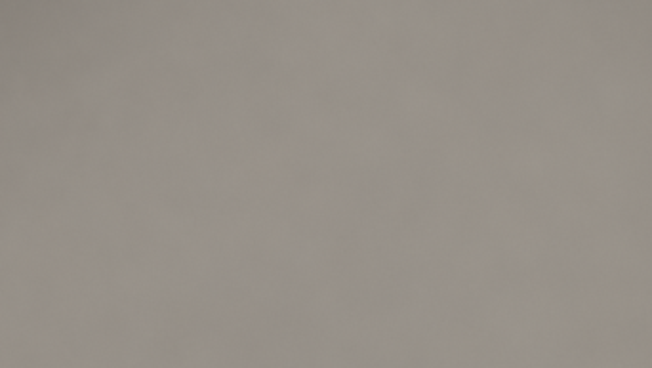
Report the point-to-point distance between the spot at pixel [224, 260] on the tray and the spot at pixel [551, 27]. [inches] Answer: 3.1
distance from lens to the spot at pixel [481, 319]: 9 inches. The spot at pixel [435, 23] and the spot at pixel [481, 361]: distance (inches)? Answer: 2.8
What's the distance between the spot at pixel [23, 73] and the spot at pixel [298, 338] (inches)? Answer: 3.1
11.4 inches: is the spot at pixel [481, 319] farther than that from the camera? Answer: Nope.
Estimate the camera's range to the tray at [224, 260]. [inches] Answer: 8.7
